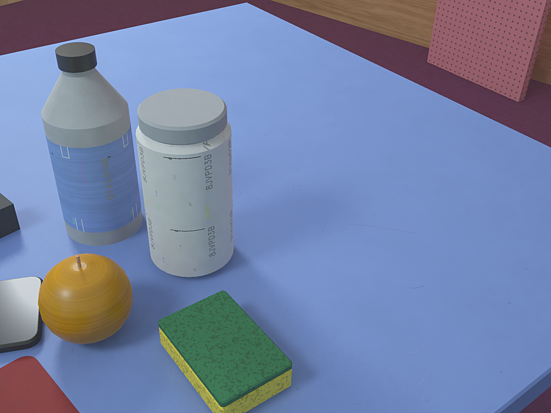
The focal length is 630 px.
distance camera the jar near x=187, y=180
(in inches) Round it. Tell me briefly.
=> About 18 inches.
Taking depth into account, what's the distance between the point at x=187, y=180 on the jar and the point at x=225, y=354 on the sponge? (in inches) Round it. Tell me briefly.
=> They're about 5 inches apart.
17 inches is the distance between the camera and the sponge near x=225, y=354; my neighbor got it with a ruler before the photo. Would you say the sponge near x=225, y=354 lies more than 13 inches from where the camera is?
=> yep
